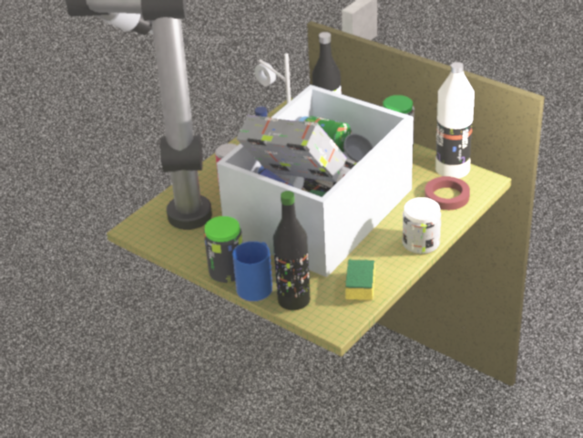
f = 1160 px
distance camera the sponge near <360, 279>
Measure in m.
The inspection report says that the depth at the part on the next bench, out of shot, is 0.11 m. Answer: 2.64
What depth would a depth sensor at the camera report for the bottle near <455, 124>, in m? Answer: 2.89
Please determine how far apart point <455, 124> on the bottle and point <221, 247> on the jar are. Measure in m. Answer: 0.69
